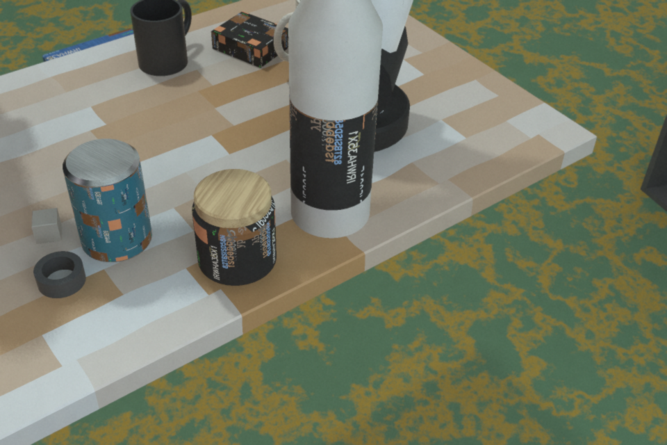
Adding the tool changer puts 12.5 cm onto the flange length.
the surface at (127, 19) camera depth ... 296.8 cm
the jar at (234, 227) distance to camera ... 80 cm
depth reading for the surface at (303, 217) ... 90.7 cm
